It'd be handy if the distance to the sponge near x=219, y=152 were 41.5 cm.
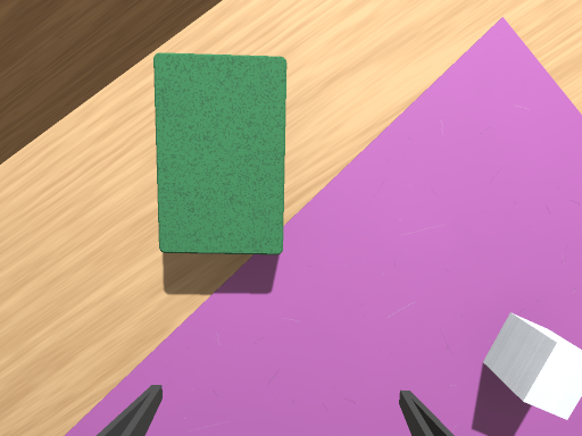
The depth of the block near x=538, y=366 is 21.9 cm.
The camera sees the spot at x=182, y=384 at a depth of 26 cm.
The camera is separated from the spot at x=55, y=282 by 24.9 cm.
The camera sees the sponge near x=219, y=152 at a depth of 20.5 cm.
